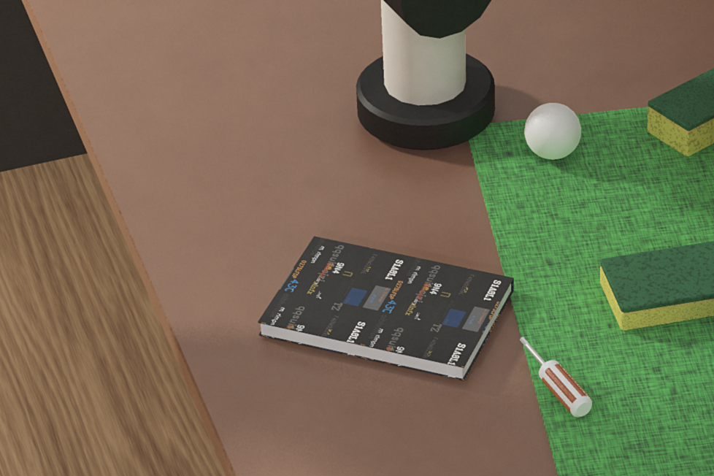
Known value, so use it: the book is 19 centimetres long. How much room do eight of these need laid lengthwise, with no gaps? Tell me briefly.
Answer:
It works out to 152 centimetres.
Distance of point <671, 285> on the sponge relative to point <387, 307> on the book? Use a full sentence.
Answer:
The vector from point <387, 307> on the book to point <671, 285> on the sponge has a length of 24 centimetres.
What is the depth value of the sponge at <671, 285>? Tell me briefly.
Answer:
The depth of the sponge at <671, 285> is 235 centimetres.
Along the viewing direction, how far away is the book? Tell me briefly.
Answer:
The depth of the book is 235 centimetres.
